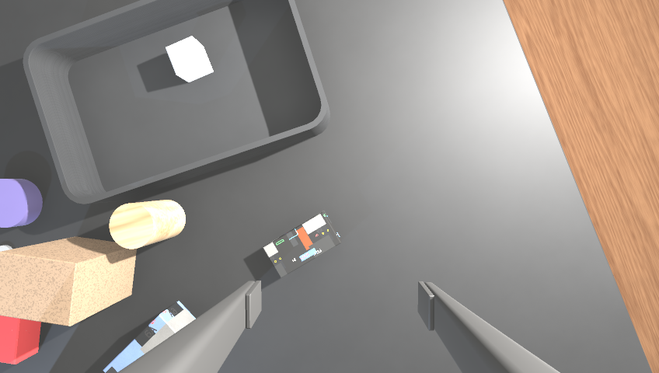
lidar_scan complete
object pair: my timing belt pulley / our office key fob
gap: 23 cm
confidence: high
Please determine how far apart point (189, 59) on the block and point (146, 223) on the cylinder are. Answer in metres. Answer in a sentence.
The straight-line distance between point (189, 59) on the block and point (146, 223) on the cylinder is 0.161 metres.
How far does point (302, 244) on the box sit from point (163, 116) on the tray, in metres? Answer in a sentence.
Between point (163, 116) on the tray and point (302, 244) on the box, the distance is 0.201 metres.
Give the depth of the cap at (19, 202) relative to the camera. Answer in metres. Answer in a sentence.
Seen from the camera, the cap at (19, 202) lies at a depth of 0.366 metres.
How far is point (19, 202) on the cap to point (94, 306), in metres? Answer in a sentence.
As the crow flies, point (19, 202) on the cap to point (94, 306) is 0.15 metres.
